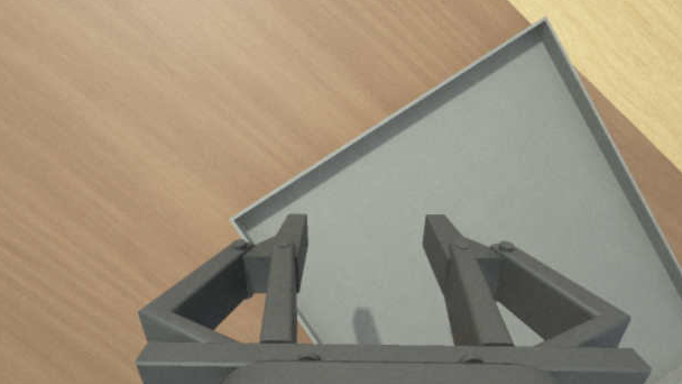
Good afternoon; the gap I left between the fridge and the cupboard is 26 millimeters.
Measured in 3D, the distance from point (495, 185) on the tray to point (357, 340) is 138 millimeters.
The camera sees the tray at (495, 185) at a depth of 219 millimeters.
